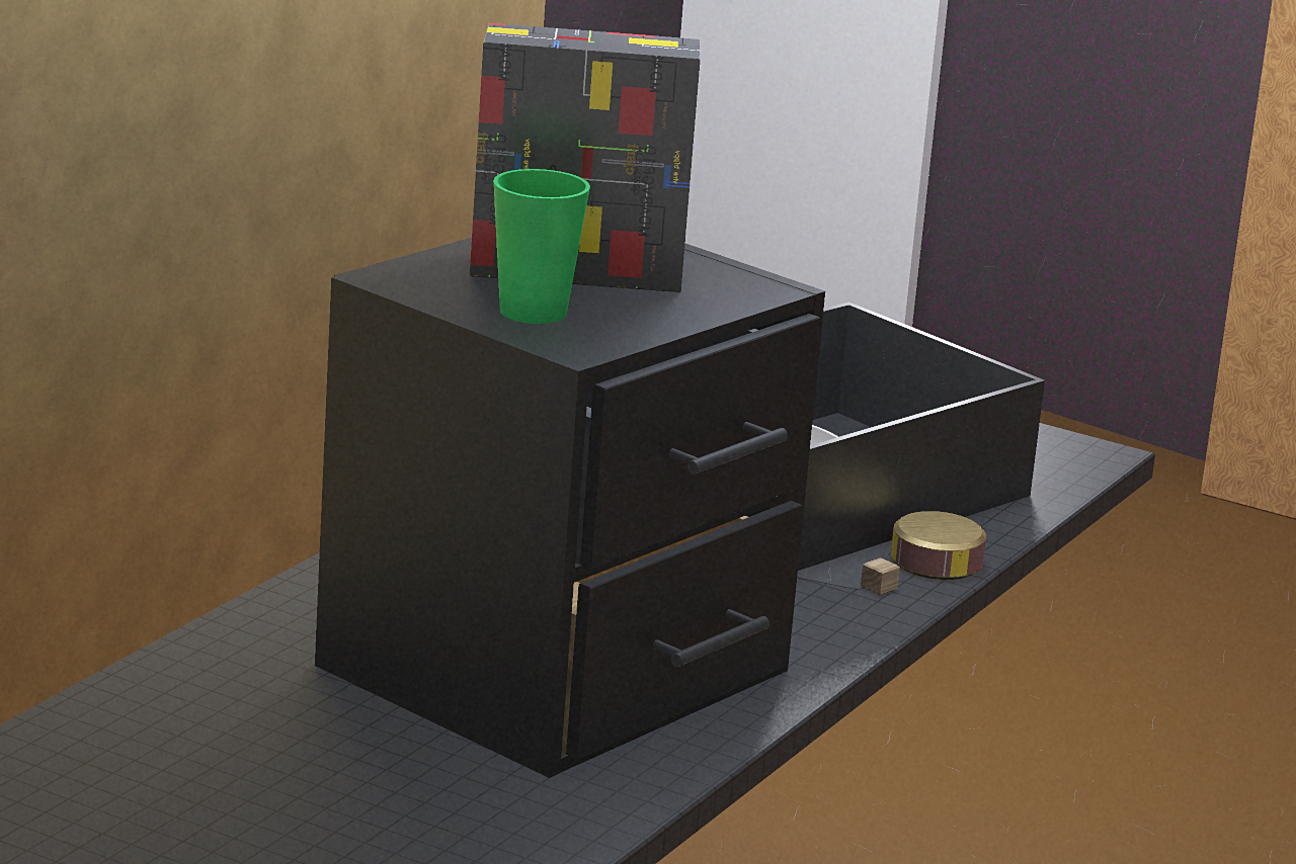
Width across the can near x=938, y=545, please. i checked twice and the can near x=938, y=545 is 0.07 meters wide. 0.07 meters
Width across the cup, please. 0.05 meters
